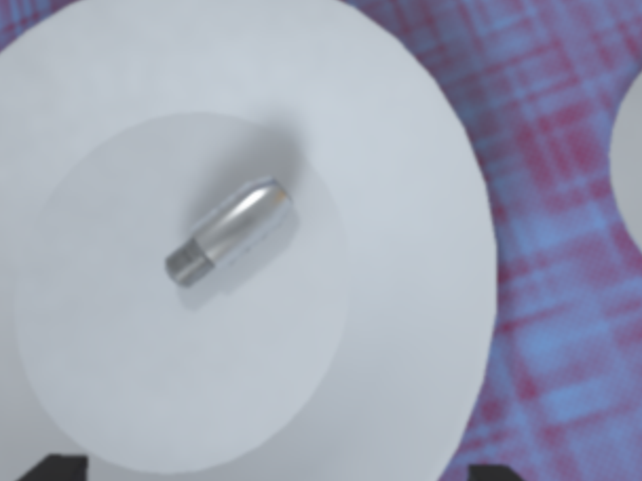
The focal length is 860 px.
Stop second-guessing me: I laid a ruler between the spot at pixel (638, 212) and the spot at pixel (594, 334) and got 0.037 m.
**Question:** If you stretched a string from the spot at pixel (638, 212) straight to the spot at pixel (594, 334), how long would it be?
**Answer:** 0.037 m

